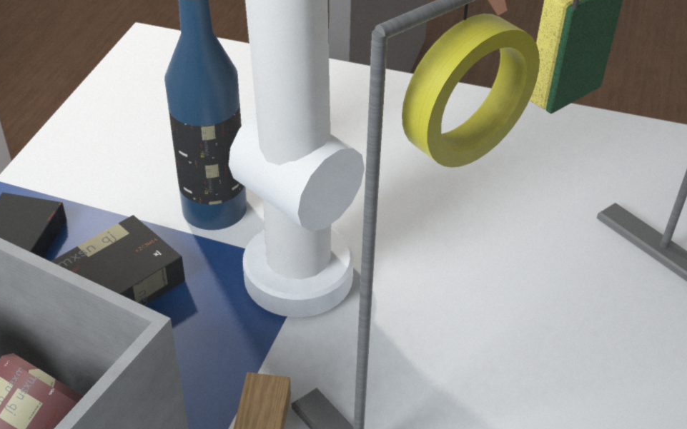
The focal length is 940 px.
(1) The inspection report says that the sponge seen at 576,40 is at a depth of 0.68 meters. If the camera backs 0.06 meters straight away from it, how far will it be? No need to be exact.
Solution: 0.74 meters.
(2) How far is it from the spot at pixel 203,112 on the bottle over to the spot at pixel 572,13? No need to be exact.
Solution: 0.42 meters.
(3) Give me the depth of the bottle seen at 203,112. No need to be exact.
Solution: 0.94 meters.
